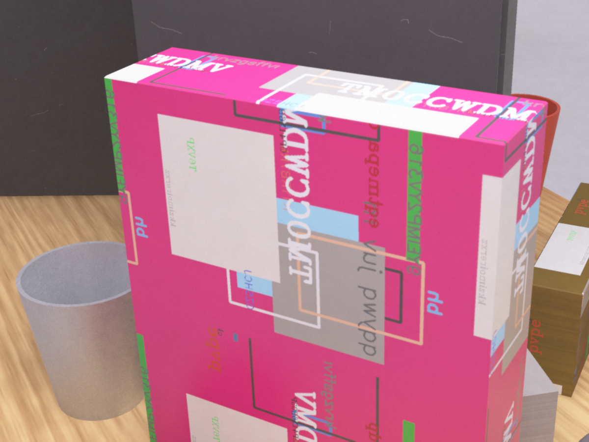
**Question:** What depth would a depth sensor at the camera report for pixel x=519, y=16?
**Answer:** 4010 millimeters

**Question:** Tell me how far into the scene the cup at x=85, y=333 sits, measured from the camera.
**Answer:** 622 millimeters

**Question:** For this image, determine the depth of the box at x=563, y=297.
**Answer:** 641 millimeters

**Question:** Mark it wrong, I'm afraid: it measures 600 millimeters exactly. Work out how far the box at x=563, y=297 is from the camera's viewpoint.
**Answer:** 600 millimeters

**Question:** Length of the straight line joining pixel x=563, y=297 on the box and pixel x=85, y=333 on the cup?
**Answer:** 293 millimeters

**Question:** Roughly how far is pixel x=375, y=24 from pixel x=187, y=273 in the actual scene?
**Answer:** 169 millimeters

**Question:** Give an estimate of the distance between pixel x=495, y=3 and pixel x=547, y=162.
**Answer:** 404 millimeters

